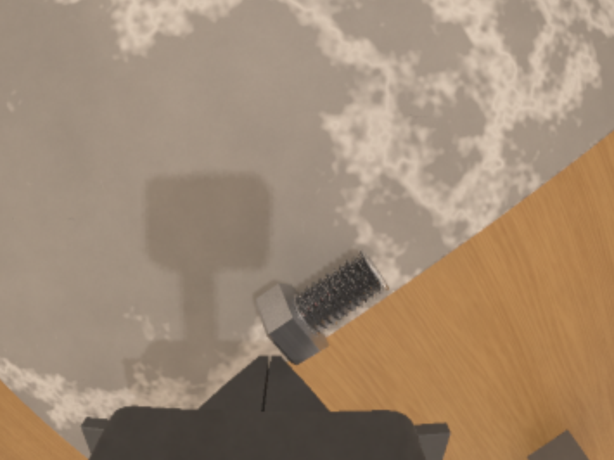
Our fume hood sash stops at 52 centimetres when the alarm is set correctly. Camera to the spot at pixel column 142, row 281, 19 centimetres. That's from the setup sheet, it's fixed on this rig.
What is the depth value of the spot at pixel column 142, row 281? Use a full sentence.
The spot at pixel column 142, row 281 is at a depth of 19 centimetres.
